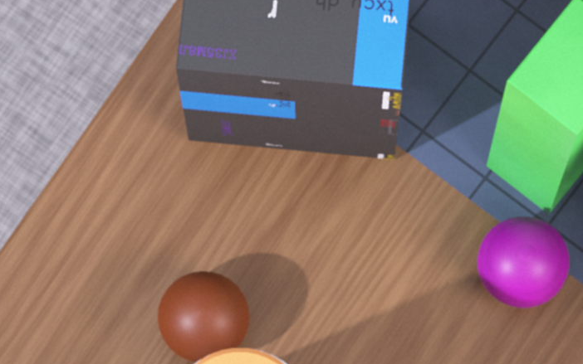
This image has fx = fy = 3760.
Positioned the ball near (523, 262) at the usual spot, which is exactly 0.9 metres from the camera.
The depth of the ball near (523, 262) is 0.9 metres.
